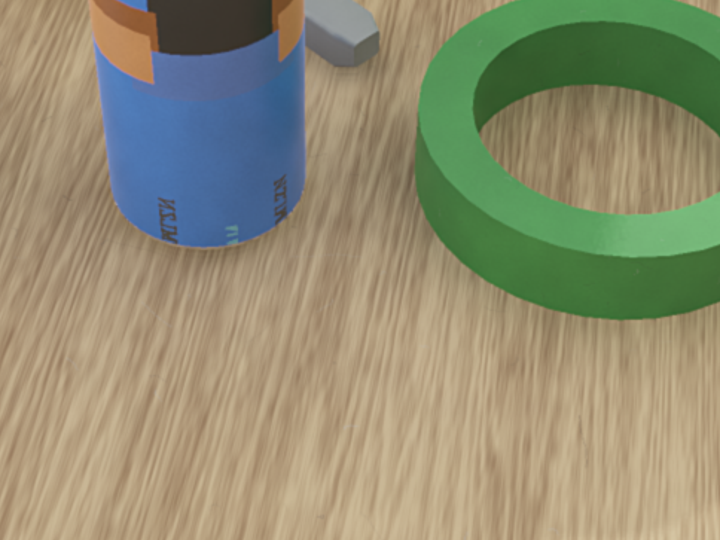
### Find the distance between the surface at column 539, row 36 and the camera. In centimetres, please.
49.7 cm

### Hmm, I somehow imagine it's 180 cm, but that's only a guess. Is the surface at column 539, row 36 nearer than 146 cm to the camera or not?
yes

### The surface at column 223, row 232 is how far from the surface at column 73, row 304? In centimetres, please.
4.3 cm

